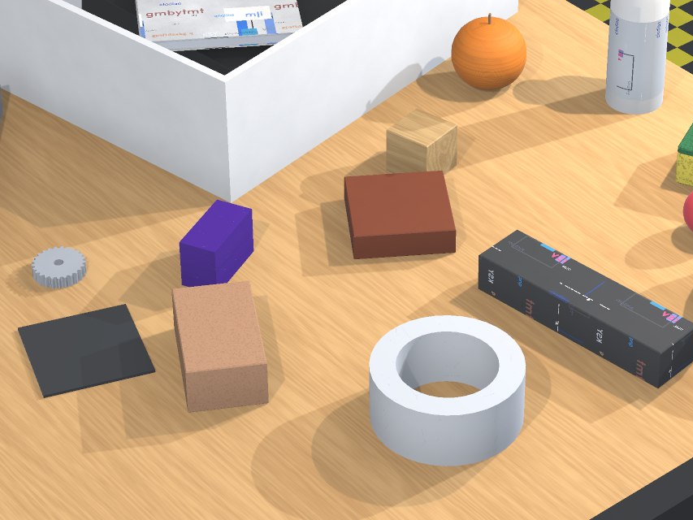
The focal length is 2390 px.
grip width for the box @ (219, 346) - 0.06 m
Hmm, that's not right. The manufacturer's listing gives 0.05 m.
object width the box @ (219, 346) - 0.05 m
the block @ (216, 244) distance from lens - 1.51 m
